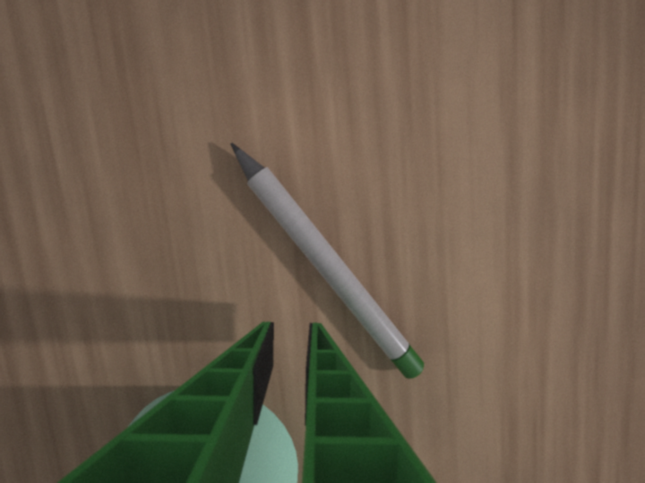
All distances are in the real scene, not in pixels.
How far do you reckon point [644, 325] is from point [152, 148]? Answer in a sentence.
A straight line from point [644, 325] to point [152, 148] would be 22.4 cm long.
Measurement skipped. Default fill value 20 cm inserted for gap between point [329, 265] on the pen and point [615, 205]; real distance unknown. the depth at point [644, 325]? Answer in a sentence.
Relative to the camera, point [644, 325] sits at a depth of 15.6 cm.
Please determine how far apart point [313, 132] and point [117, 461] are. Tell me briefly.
The distance from point [313, 132] to point [117, 461] is 12.1 cm.
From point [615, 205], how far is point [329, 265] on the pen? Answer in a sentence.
Measured in 3D, the distance from point [329, 265] on the pen to point [615, 205] is 12.2 cm.
